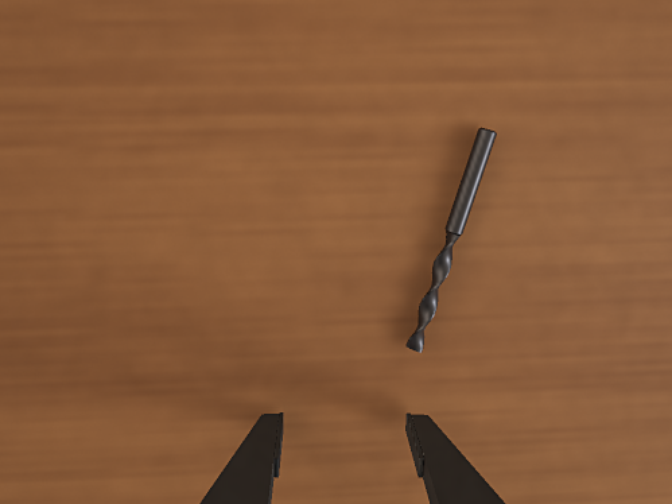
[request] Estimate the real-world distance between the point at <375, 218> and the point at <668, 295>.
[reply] 95 mm
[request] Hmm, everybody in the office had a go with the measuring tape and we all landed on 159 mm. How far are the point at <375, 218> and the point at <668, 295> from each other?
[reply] 159 mm
